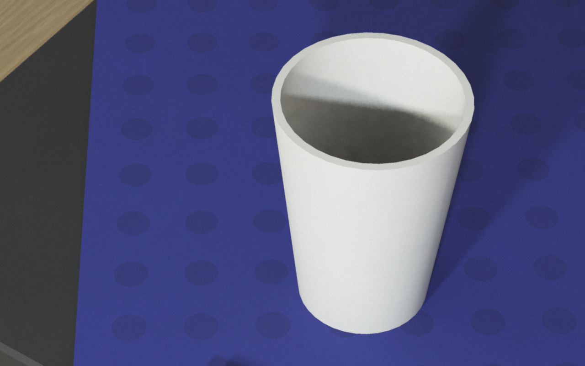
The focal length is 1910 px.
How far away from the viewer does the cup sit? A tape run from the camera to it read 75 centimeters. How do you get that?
Depth ≈ 75.0 cm (given)
Answer: 75.0 cm
